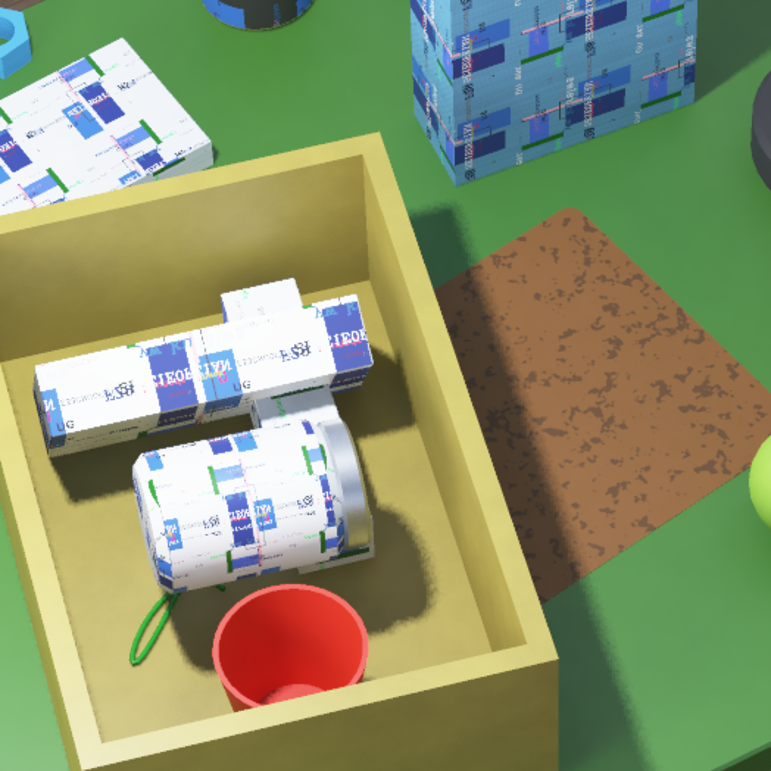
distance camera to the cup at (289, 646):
2.56m
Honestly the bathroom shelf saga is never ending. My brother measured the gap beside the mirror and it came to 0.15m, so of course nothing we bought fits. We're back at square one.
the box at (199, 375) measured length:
0.19m
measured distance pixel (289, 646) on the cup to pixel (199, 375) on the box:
0.17m
